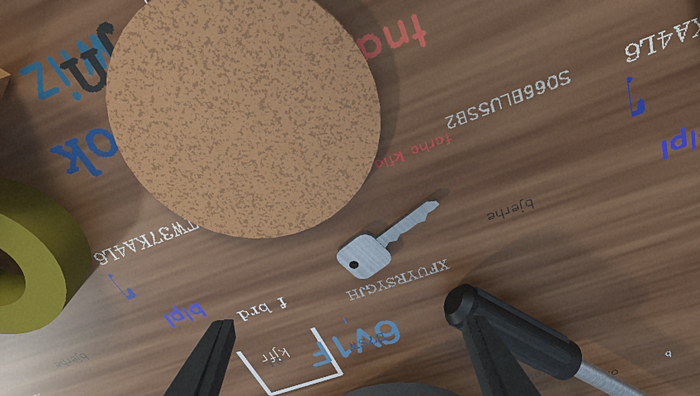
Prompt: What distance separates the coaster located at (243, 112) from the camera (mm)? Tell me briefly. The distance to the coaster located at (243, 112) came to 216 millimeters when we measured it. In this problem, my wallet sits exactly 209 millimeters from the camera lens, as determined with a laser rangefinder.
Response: Based on your figure, 216 millimeters.

